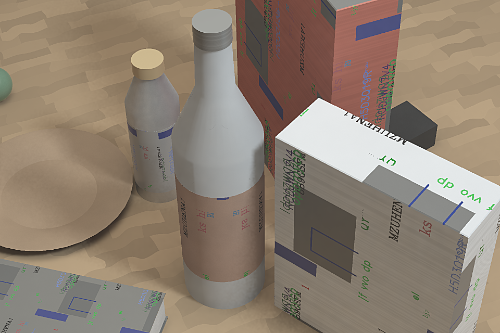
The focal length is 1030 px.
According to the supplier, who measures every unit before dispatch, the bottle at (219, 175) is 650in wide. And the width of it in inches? I think there's been a mix-up: it looks like 2.9in, not 650in.
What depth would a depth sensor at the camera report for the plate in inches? approx. 41.4in
